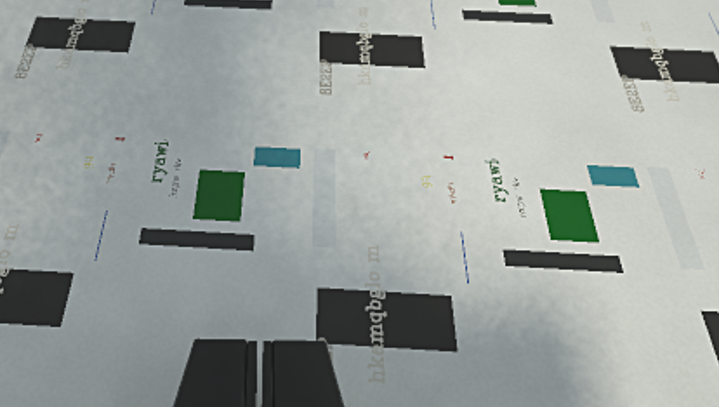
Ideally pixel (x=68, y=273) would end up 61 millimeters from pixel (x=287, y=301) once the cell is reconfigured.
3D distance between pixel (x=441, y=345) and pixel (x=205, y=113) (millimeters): 75
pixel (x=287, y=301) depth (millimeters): 139
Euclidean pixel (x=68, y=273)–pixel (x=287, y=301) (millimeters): 44
